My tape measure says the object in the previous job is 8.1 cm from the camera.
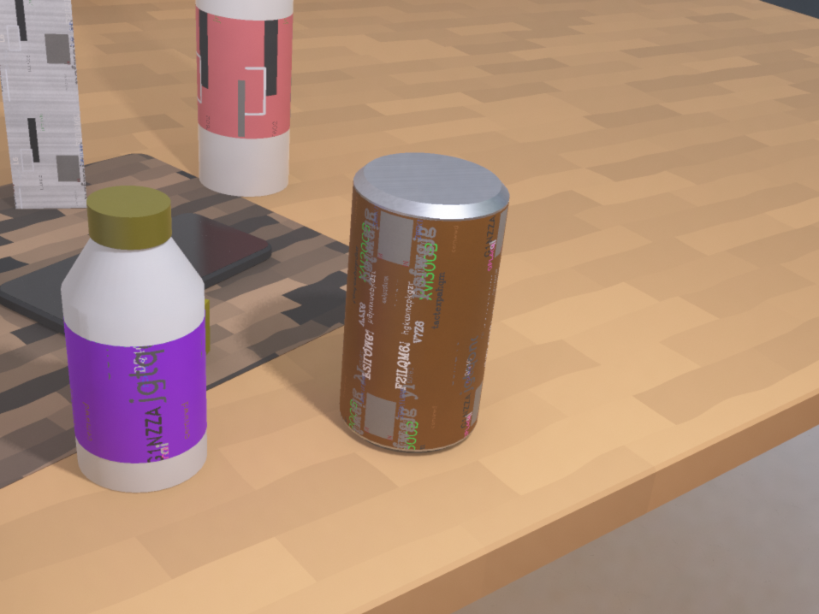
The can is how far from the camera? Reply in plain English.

The z-distance from the camera to the can is 43.6 cm.

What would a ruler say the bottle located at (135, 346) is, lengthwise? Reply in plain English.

Along its longest axis, the bottle located at (135, 346) measures 12.4 cm.

